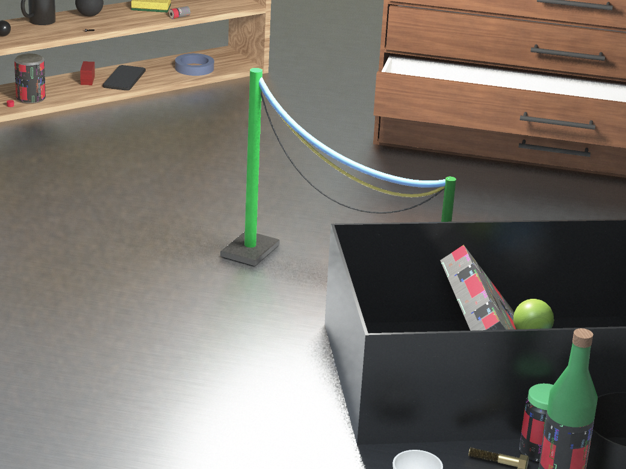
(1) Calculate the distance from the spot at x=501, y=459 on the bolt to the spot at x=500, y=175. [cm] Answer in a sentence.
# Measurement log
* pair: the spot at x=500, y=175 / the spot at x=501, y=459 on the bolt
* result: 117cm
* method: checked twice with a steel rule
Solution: In the real scene, the spot at x=501, y=459 on the bolt and the spot at x=500, y=175 are separated by 117cm, point to point.
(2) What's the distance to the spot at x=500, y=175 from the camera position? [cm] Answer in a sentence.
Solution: The spot at x=500, y=175 is at a depth of 351cm.
